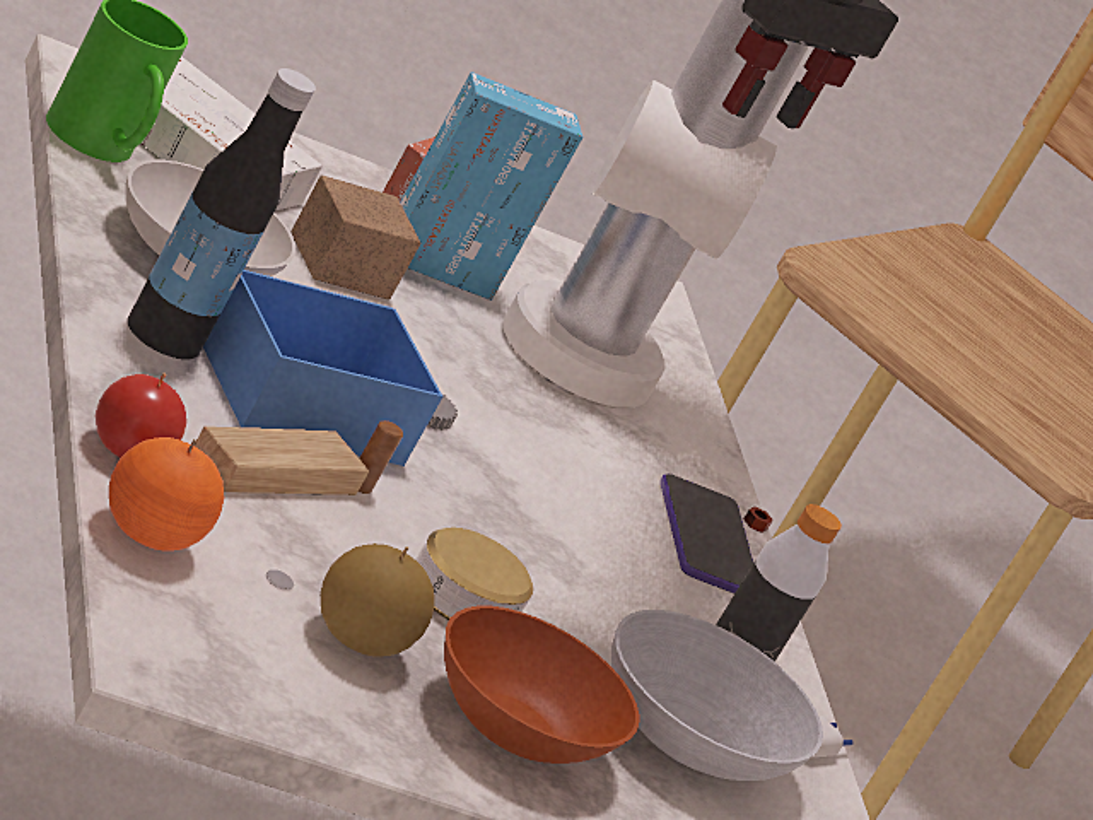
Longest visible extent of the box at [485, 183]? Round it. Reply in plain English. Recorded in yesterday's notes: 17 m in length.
I think there's been a mix-up: it looks like 17 centimeters, not 17 m.
